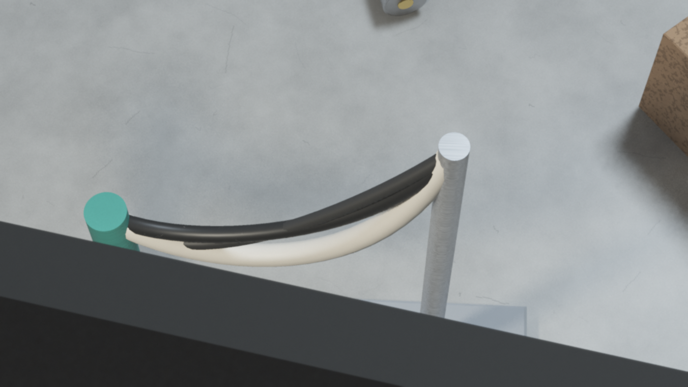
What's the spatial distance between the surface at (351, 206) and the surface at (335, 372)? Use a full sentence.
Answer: The segment joining the surface at (351, 206) and the surface at (335, 372) has a length of 0.411 m.
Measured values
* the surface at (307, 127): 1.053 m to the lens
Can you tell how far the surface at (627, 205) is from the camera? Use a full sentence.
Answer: Relative to the camera, the surface at (627, 205) sits at a depth of 1.027 m.
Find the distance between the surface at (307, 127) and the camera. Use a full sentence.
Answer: The depth of the surface at (307, 127) is 1.053 m.
